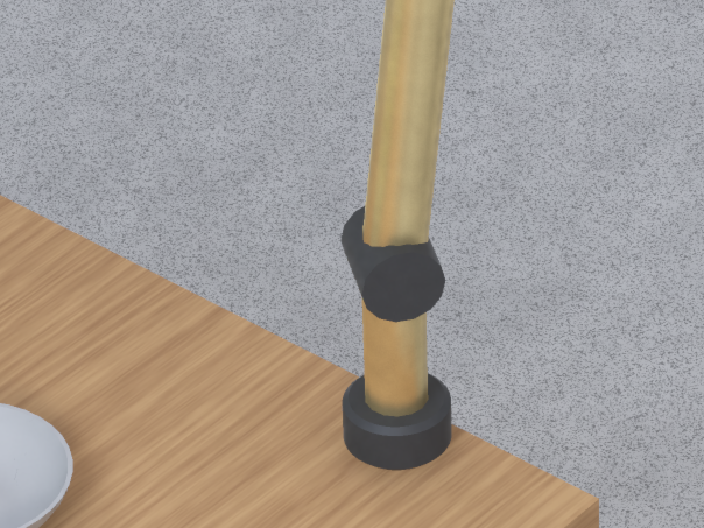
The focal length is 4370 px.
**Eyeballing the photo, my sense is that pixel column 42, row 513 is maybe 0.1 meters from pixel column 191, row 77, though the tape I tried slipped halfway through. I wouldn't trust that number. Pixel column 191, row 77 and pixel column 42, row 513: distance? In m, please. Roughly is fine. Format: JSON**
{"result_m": 1.6}

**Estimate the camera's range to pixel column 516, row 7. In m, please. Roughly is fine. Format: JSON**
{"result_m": 4.4}

